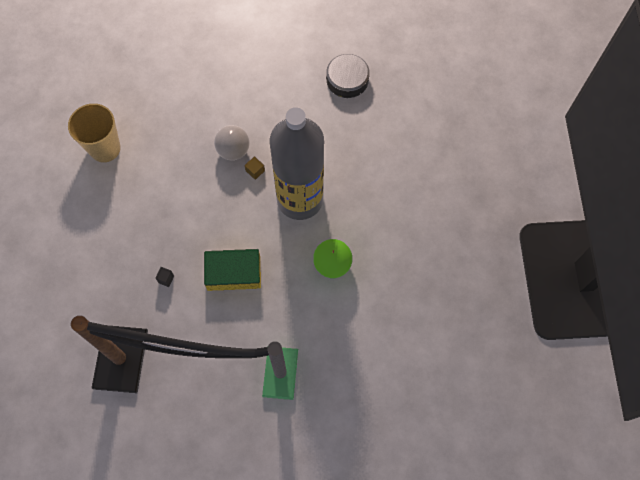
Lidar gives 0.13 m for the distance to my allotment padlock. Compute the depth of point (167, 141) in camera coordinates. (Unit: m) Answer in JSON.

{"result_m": 1.5}

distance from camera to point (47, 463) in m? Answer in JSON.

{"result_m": 1.29}

